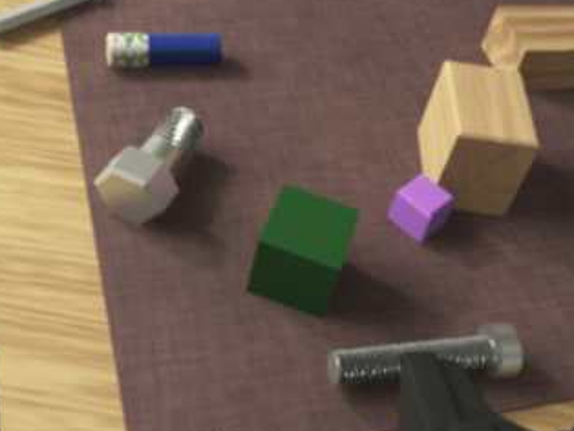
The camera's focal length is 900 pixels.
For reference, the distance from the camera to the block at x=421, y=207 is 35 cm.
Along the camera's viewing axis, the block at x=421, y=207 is 35 cm out.
